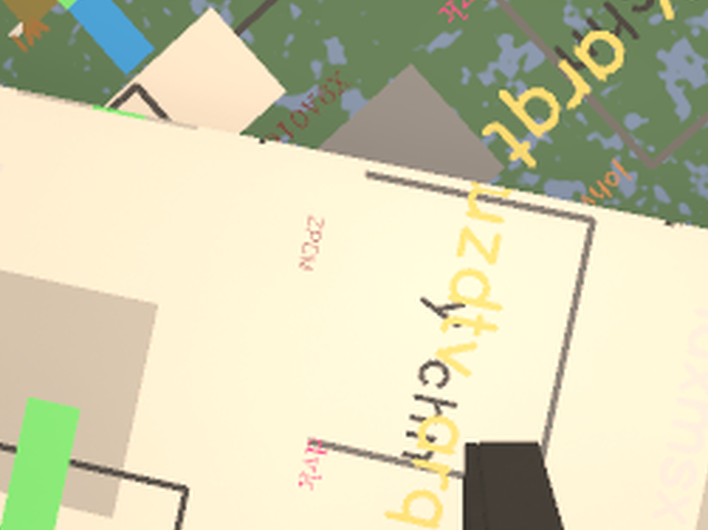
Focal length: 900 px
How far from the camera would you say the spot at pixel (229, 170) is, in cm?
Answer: 17.7 centimeters
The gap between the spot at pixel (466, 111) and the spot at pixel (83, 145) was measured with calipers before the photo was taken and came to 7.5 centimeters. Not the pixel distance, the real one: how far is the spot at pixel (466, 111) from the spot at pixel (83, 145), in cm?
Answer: 7.5 centimeters
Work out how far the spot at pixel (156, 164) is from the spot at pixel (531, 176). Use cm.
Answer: 7.3 centimeters
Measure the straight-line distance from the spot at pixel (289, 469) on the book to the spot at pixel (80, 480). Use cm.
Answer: 4.1 centimeters
